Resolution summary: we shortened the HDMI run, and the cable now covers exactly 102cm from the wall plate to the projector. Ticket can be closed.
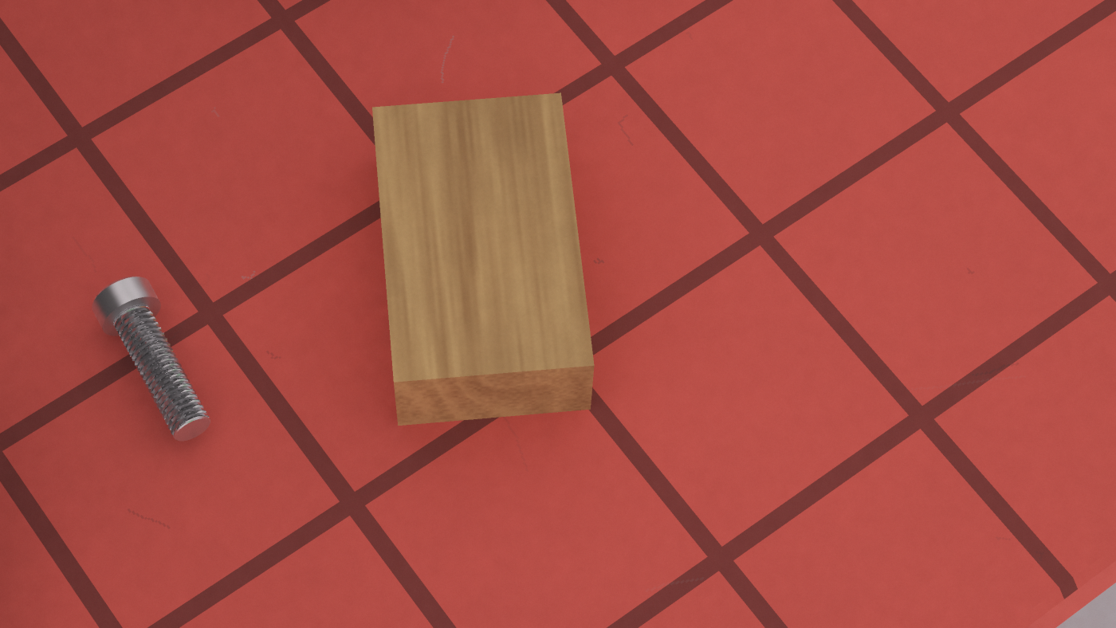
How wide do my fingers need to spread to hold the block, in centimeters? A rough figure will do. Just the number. 4
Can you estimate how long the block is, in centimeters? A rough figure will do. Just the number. 6
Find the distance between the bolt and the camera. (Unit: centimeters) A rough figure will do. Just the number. 44
